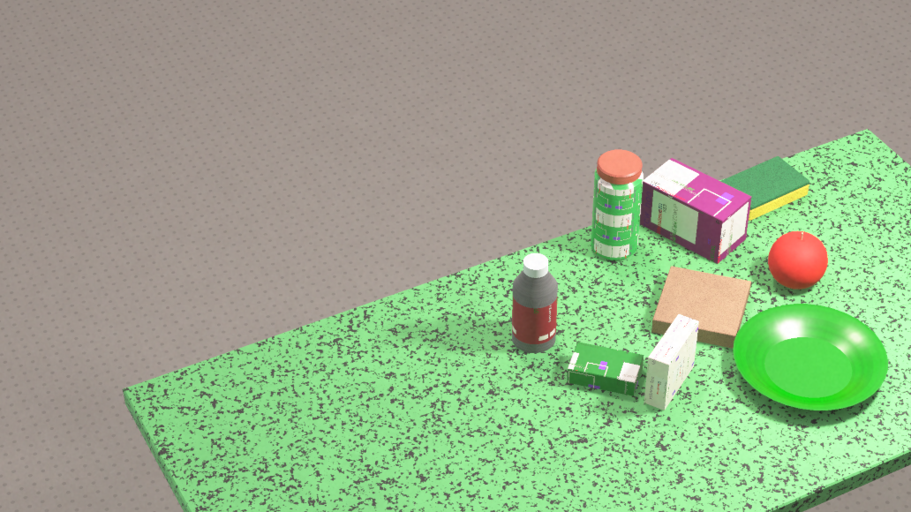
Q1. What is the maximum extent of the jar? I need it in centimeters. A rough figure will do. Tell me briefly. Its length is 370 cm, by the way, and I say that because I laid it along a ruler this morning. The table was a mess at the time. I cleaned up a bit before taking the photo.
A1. Roughly 15 cm. The 370 cm figure must have the wrong number or unit.

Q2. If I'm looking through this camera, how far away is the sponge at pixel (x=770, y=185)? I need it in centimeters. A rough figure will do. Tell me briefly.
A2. It's about 237 cm away.

